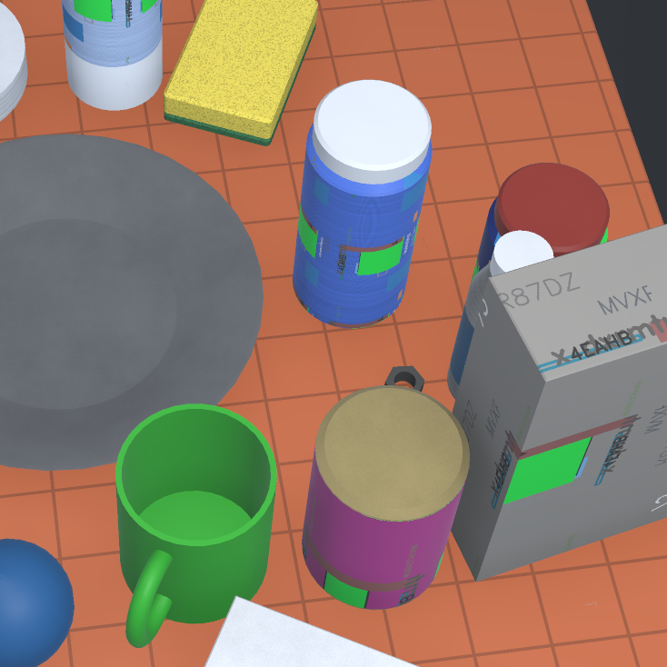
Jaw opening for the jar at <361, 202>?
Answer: 6.3 centimeters.
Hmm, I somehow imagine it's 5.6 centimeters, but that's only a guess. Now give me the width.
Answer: 6.3 centimeters.
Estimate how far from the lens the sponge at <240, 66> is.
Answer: 107.1 centimeters.
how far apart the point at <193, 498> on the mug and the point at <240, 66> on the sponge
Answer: 28.9 centimeters.
